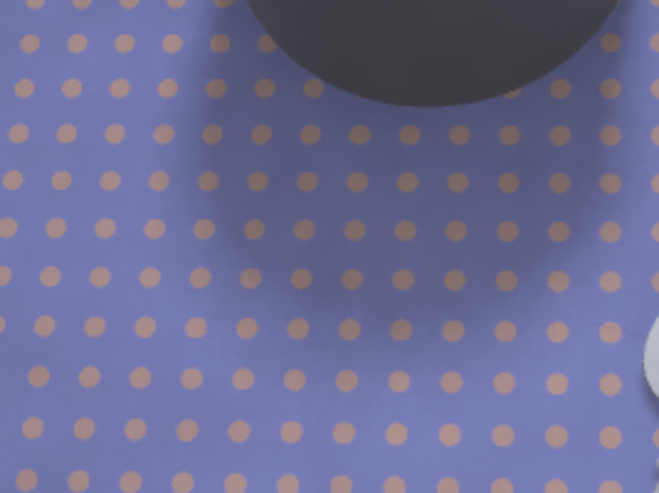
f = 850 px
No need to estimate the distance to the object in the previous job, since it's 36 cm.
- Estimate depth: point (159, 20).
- 22.2 cm
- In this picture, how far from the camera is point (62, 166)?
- 21.6 cm
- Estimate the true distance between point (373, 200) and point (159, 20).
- 6.9 cm
